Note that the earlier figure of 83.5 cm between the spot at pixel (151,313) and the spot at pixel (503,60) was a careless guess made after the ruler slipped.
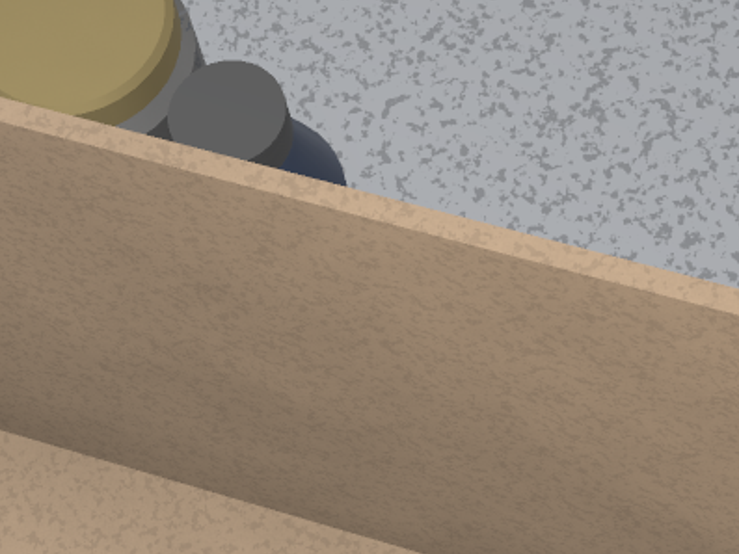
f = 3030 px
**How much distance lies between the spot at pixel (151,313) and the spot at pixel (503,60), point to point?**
20.7 cm

